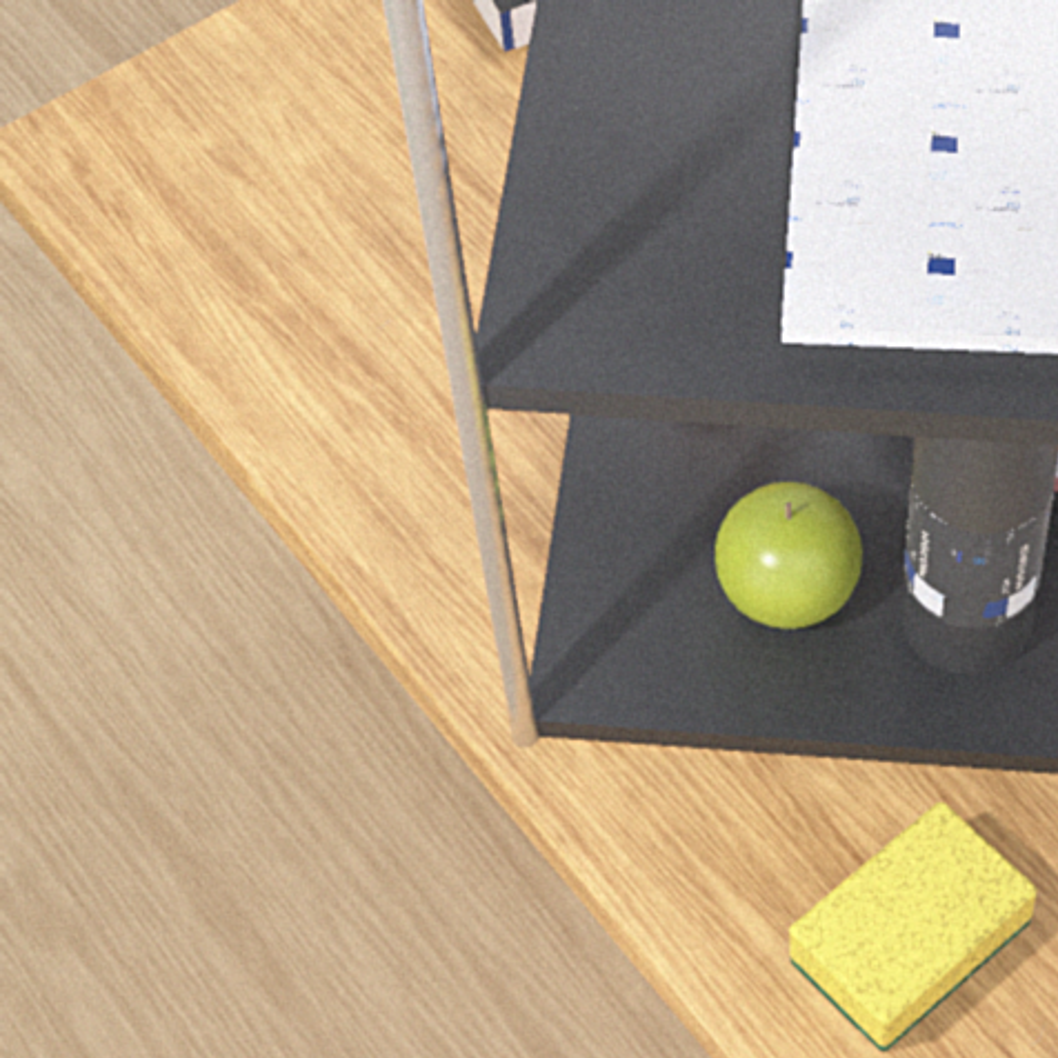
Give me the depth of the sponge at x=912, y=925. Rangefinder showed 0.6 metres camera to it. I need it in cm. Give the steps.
Distance ≈ 60.0 cm (given)
So the depth is 60.0 cm.
